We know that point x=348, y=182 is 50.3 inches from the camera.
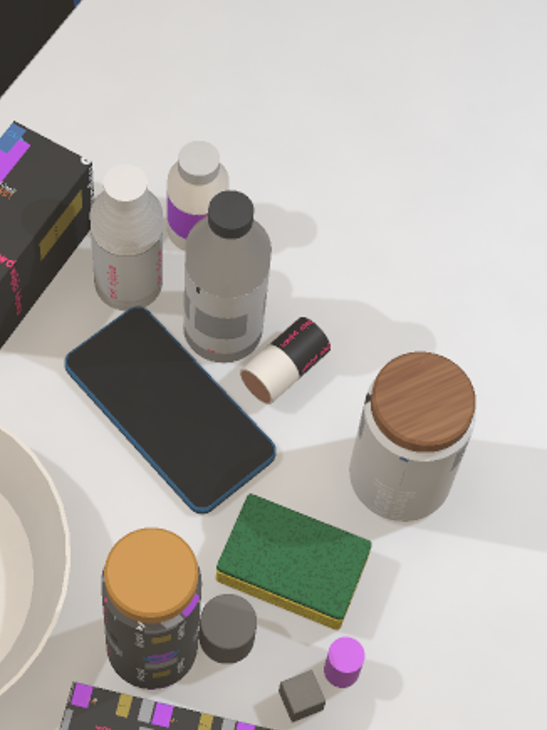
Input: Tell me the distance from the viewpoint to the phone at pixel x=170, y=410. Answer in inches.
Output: approx. 46.3 inches
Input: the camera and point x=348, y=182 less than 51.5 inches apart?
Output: yes
